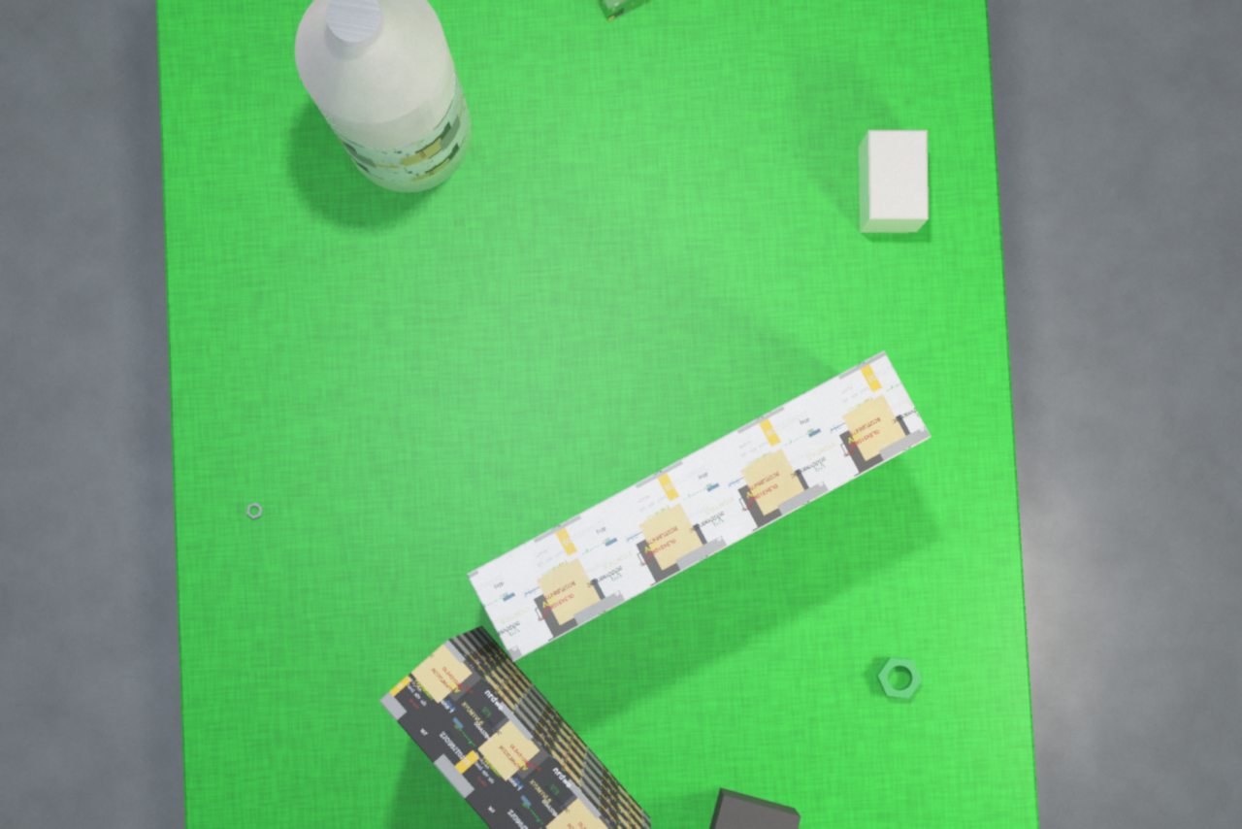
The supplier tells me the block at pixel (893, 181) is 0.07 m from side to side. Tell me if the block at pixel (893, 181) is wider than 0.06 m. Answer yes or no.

yes

